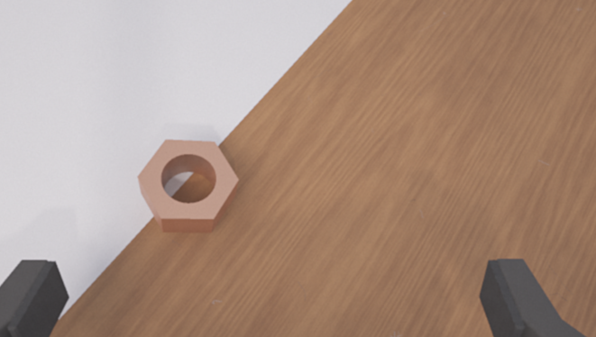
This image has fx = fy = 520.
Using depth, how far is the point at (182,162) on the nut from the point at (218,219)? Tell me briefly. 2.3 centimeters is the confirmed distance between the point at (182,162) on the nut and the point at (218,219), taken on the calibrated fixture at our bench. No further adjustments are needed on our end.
Based on your figure, 2.3 centimeters.
